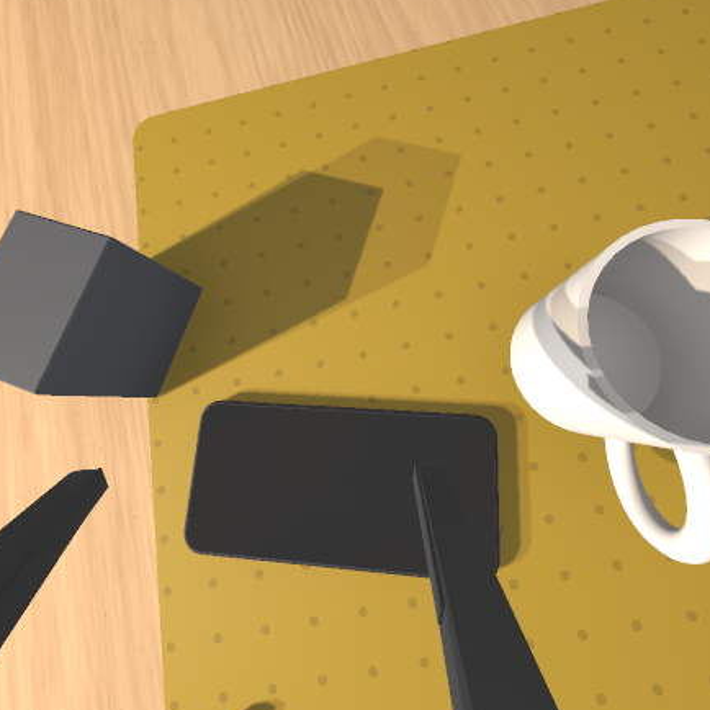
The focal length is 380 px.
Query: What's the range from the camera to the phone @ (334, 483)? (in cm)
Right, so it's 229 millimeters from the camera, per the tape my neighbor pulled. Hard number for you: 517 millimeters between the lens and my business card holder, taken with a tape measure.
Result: 22.9 cm
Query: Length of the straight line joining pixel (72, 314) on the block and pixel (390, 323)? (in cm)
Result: around 16.8 cm
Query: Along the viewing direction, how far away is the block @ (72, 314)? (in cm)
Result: around 18 cm
